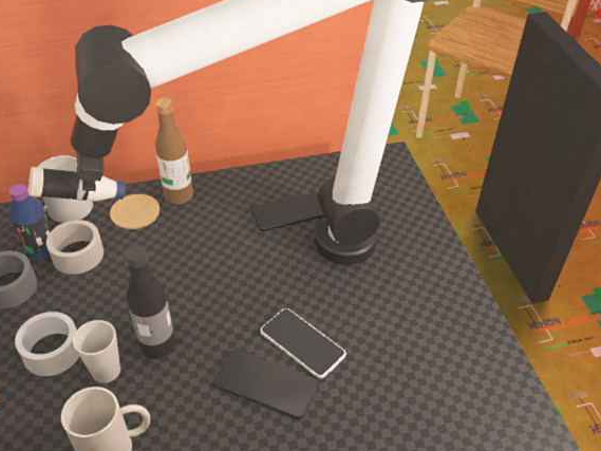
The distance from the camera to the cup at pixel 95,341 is 110.4cm.
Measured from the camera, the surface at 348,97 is 176.1cm away.
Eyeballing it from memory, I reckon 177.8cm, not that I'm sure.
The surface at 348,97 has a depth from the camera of 176.1cm.
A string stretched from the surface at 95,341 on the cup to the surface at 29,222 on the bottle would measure 28.3cm.
